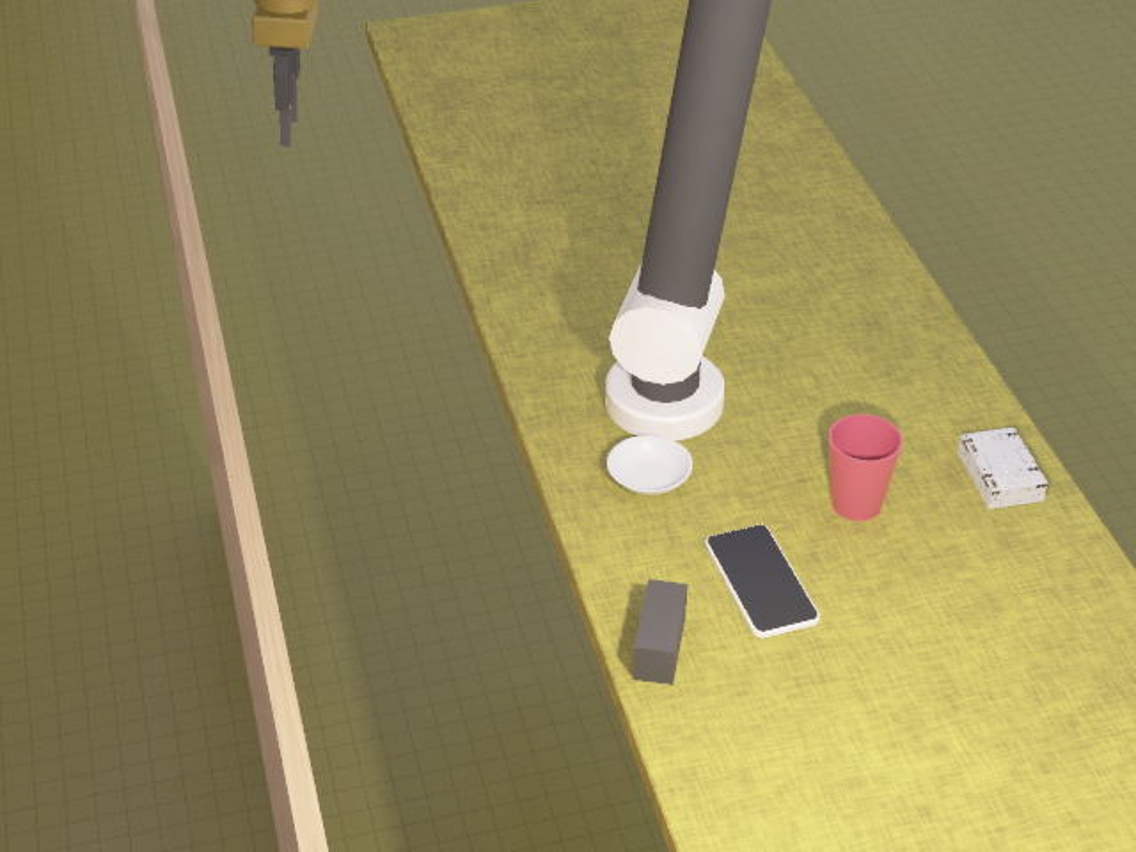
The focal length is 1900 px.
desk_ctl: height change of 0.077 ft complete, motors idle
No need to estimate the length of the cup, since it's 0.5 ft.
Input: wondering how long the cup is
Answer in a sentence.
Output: I'll go with the given 0.5 ft.
